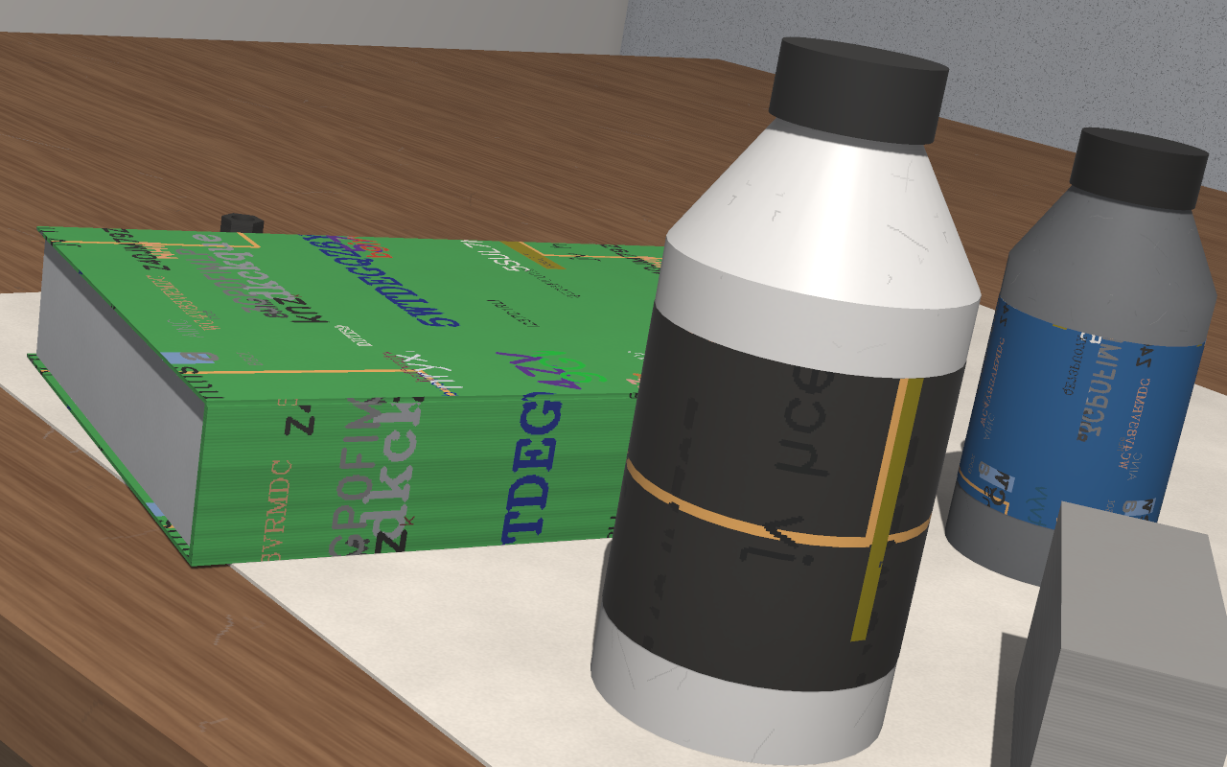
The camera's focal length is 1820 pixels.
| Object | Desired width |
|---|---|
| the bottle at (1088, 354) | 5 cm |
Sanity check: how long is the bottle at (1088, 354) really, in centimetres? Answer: 11.1 cm.
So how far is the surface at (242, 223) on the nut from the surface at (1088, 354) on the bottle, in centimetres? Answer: 32.5 cm.
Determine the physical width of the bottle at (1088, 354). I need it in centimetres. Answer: 4.9 cm.
